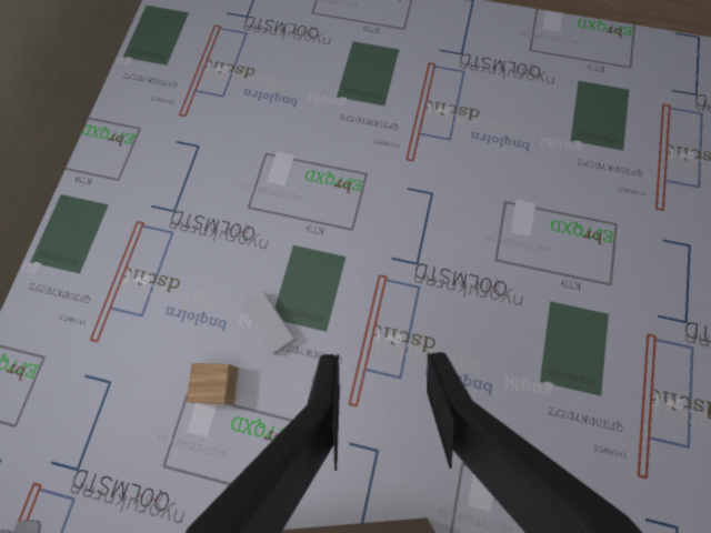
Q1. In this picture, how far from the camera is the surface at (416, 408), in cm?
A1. 47.5 cm

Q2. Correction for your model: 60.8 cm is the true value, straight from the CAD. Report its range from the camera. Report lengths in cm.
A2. 60.8 cm

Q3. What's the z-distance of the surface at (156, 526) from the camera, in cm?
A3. 57.7 cm

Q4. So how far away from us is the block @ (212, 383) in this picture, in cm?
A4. 57.9 cm

